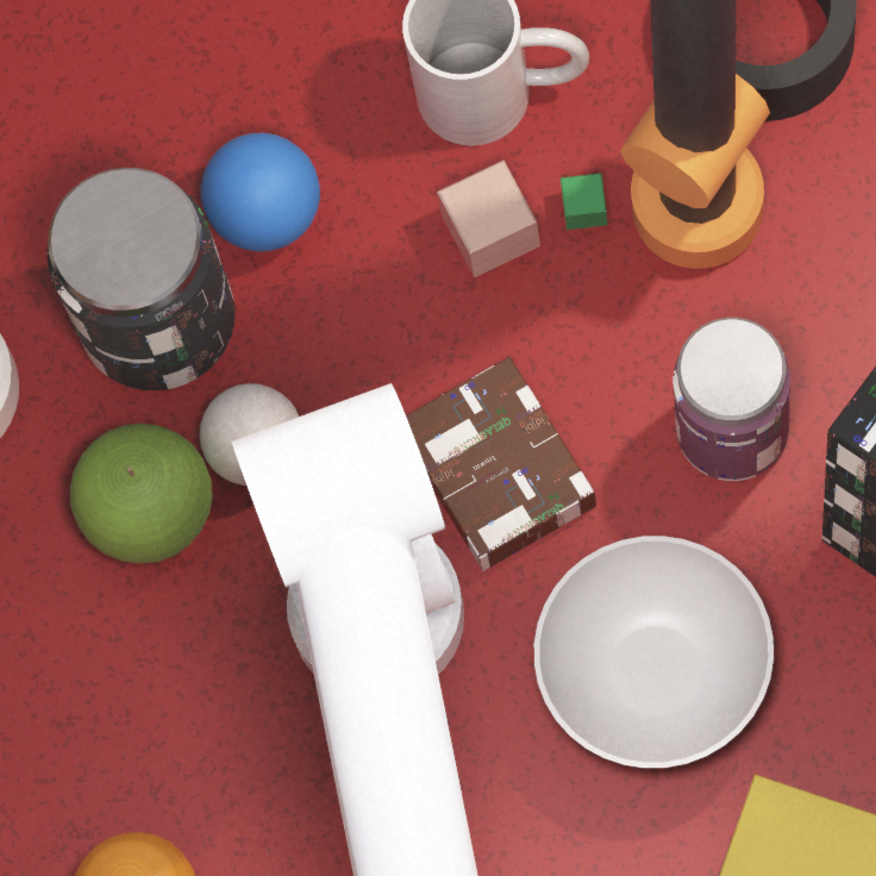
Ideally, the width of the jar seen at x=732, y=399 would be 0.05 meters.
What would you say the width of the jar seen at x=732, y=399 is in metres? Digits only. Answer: 0.06
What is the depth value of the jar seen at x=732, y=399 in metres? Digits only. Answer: 2.25
